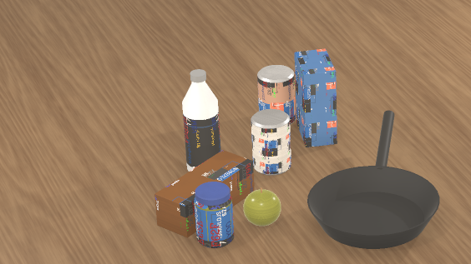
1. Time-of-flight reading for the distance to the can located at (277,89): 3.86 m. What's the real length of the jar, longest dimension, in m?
0.14 m.
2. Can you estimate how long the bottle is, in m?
0.22 m end to end.
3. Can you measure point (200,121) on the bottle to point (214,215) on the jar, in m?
It comes to 0.33 m.
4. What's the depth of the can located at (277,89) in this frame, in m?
The stated value is 3.86 m.
